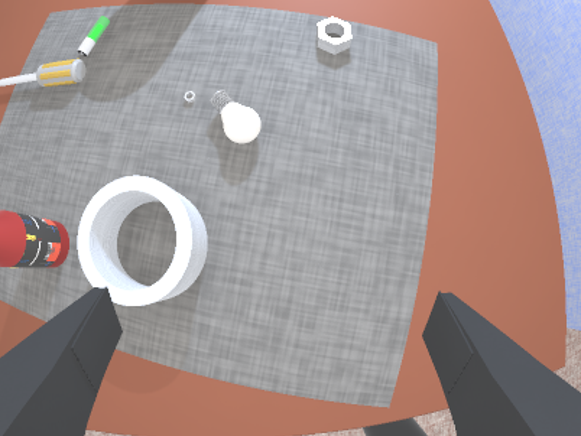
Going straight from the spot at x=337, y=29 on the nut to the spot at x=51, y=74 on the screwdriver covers 304 millimeters.
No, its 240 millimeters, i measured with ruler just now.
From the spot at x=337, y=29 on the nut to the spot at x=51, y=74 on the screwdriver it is 240 millimeters.
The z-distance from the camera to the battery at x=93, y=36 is 238 millimeters.
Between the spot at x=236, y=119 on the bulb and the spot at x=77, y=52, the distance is 187 millimeters.
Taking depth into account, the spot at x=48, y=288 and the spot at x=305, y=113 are 240 millimeters apart.
